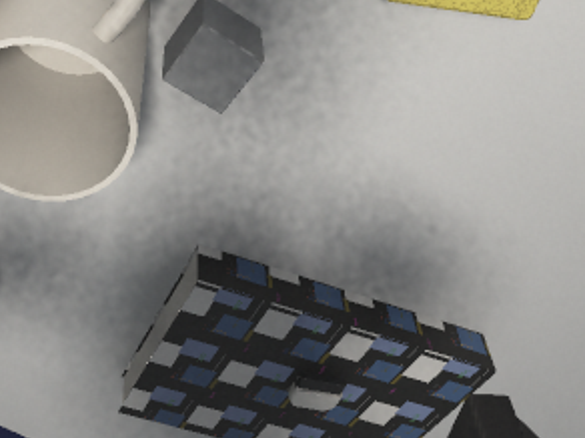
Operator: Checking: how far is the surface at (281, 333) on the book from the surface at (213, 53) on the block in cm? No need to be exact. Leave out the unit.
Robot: 21
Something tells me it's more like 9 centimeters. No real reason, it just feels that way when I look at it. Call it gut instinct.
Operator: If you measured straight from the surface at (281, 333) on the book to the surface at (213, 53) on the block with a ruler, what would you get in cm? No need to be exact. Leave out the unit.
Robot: 21
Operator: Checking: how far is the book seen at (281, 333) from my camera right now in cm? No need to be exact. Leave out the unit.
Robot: 52
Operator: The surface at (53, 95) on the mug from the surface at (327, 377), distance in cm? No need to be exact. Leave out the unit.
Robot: 28
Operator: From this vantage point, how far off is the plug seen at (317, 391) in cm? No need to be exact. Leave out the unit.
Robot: 55
